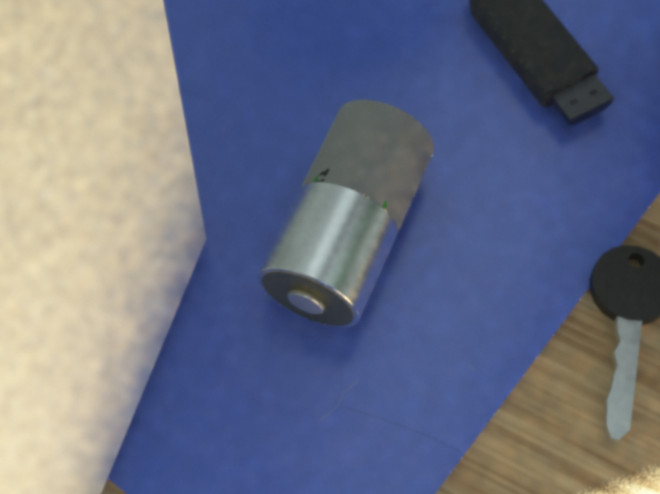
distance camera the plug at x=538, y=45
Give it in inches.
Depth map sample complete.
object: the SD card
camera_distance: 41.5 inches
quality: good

The camera is 11.7 inches from the plug at x=538, y=45.

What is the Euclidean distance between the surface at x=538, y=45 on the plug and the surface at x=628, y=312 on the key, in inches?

About 3 inches.

